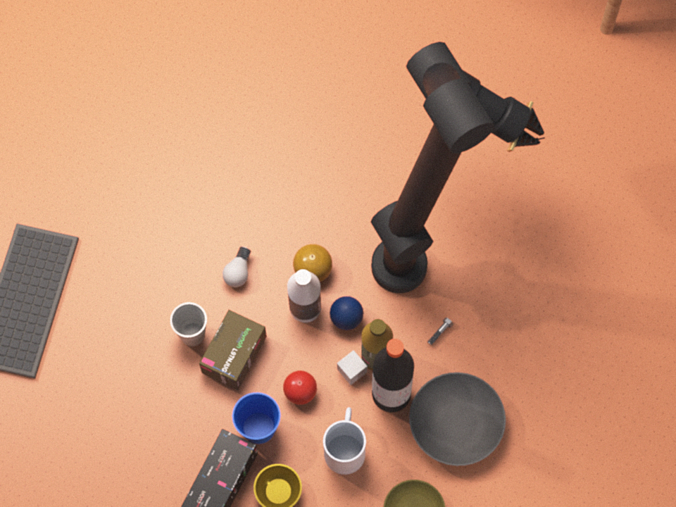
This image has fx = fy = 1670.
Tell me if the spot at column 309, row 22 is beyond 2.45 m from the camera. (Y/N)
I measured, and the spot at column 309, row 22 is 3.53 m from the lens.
Y

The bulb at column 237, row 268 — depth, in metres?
That's 3.28 m.

